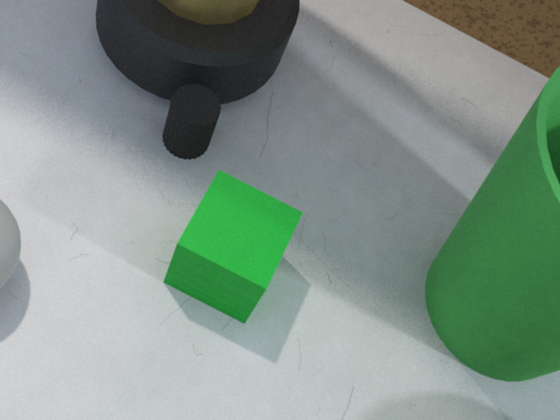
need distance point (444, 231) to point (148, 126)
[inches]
5.2 inches
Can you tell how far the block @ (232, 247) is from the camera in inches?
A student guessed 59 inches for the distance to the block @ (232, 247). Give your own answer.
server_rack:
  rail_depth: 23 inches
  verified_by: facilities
11.6 inches
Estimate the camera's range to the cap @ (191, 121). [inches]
12.8 inches
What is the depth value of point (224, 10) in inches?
13 inches
